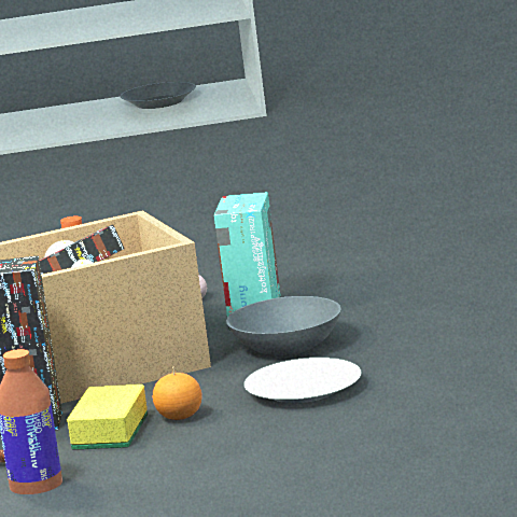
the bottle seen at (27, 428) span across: 0.06 meters.
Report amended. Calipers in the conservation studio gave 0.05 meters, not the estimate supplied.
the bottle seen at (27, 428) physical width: 0.05 meters.
